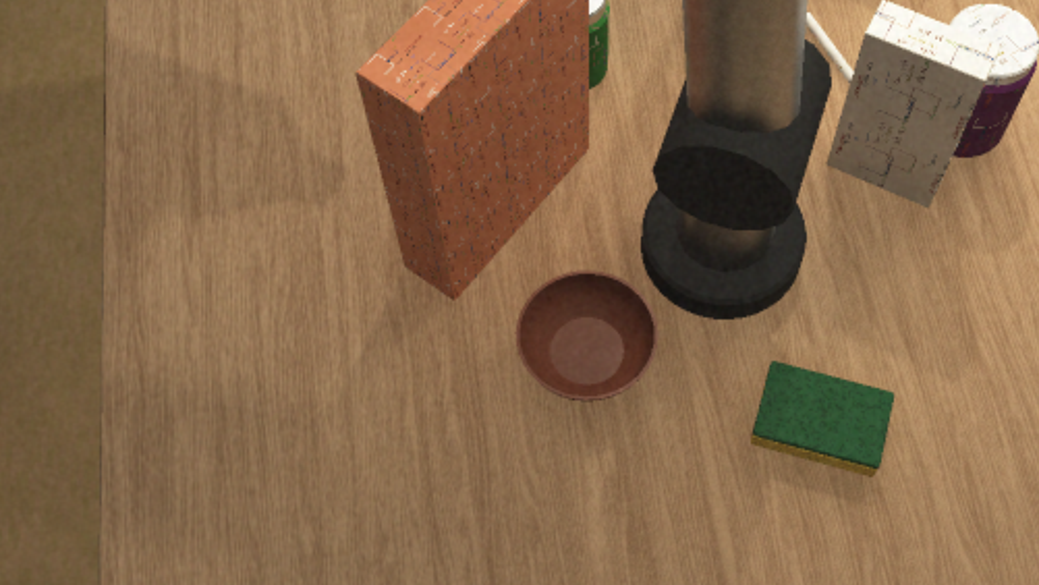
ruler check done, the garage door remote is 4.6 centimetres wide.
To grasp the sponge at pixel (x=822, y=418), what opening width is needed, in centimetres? Around 6.9 centimetres
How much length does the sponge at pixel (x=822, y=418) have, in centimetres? Around 9.9 centimetres
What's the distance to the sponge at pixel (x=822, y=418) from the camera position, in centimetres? Around 107.8 centimetres
